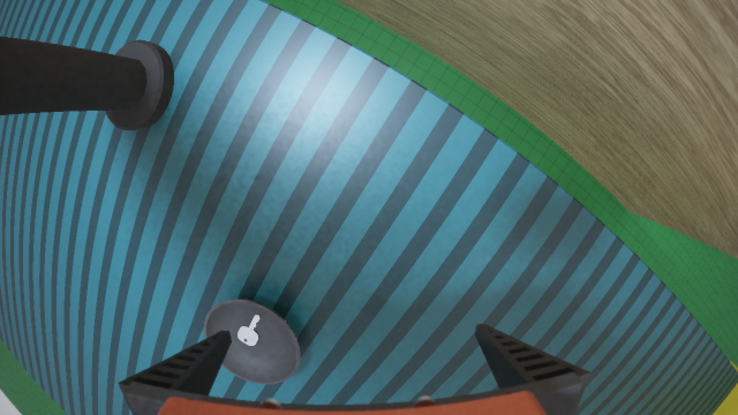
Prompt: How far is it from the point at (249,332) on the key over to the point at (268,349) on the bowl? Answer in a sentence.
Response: They're about 2.7 cm apart.

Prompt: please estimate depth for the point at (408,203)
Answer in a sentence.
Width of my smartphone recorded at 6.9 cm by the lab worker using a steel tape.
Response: That's 27.6 cm.

